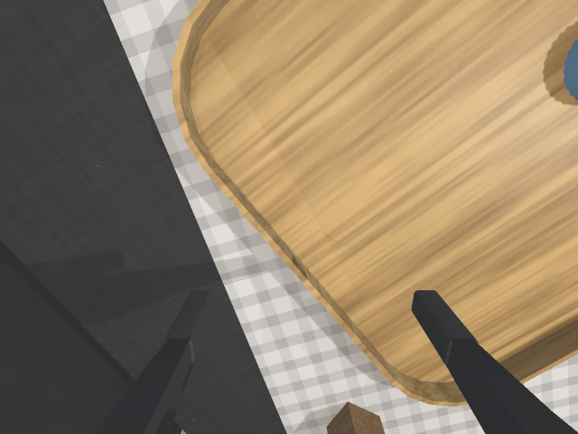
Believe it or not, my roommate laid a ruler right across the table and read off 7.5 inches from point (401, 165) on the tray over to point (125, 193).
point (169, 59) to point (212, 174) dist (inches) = 3
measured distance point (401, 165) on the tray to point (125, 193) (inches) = 7.5
